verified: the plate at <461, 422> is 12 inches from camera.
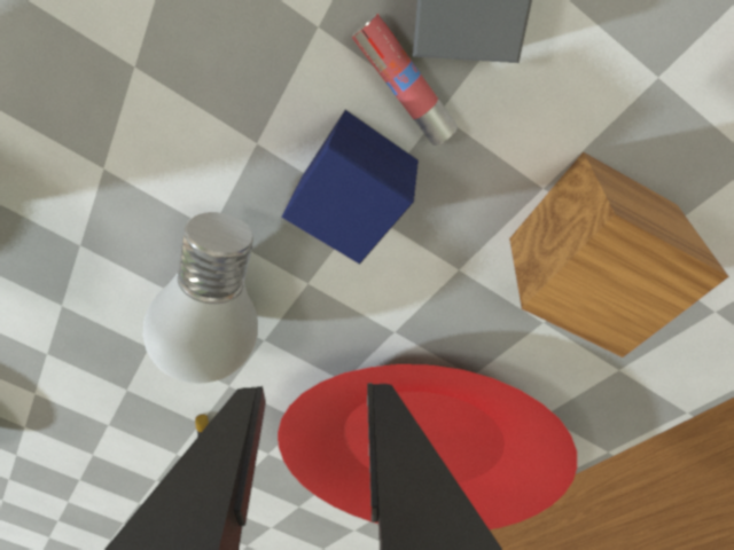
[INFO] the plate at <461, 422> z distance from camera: 12 inches
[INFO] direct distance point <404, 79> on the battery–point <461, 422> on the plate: 8.3 inches
